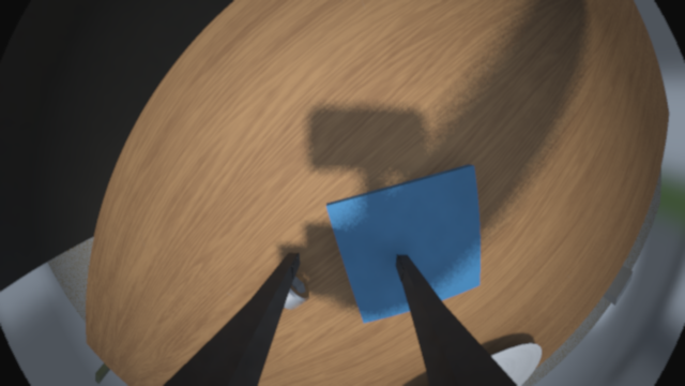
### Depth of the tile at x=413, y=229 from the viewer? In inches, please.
The scene depth at the tile at x=413, y=229 is 6 inches.

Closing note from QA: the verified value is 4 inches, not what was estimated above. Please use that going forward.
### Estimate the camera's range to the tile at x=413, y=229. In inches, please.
The camera sees the tile at x=413, y=229 at a depth of 4 inches.

